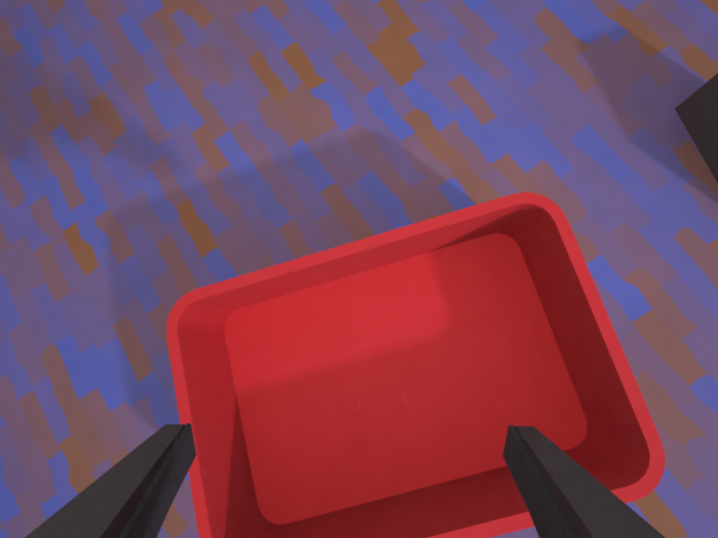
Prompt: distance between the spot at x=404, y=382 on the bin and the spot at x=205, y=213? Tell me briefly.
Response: Somewhere around 6.9 inches.

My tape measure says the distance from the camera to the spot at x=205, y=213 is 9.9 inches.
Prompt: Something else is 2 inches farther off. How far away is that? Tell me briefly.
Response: It works out to 11.9 inches.

